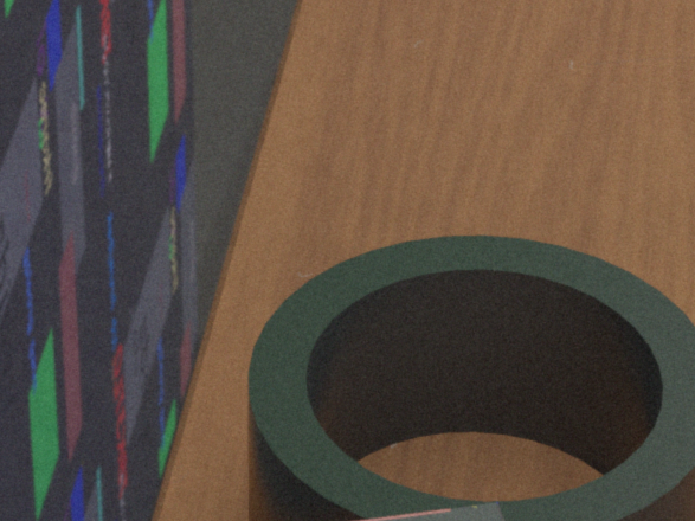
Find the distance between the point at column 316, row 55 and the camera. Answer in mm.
888 millimetres
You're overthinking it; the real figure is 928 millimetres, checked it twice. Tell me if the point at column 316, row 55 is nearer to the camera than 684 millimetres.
No
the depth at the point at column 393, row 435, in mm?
799 millimetres
